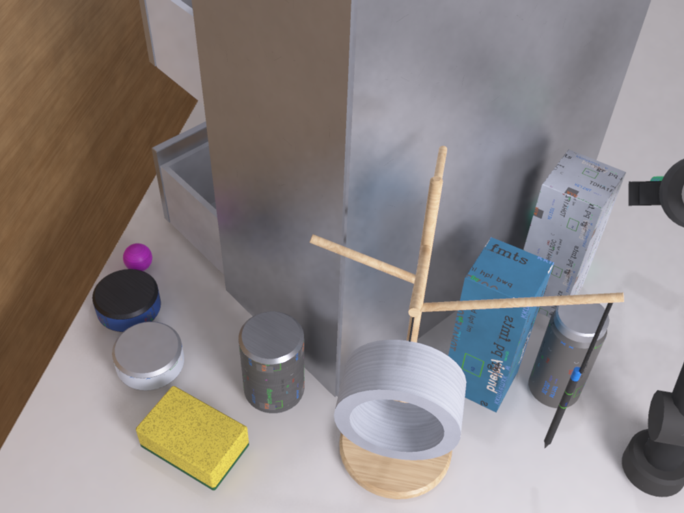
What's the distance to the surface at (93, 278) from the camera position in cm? It's roughly 147.3cm from the lens.
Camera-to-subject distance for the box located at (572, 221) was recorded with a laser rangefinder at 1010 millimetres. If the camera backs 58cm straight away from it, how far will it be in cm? That would be 159cm.
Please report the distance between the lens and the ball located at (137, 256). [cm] 114.5cm from the camera.
